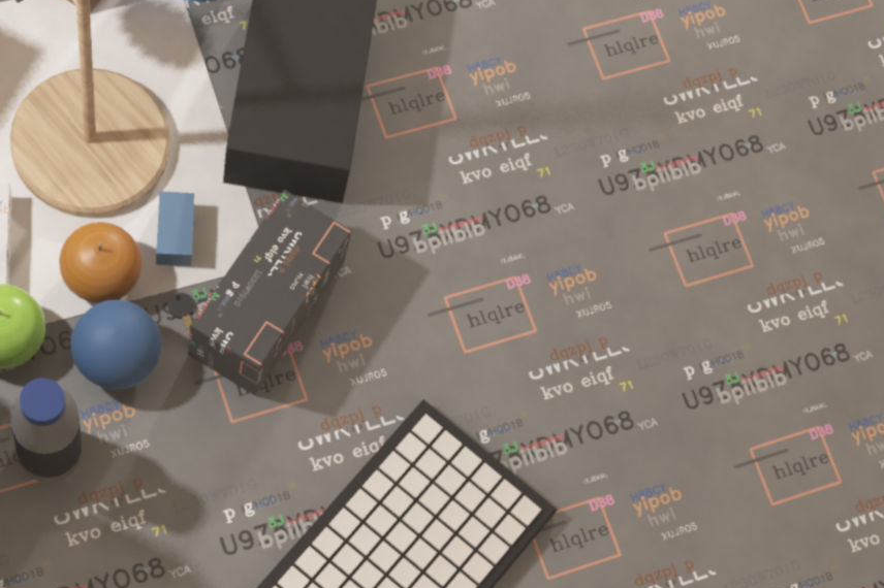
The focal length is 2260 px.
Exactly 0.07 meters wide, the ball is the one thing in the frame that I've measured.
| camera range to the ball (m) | 1.78 |
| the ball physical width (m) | 0.07 |
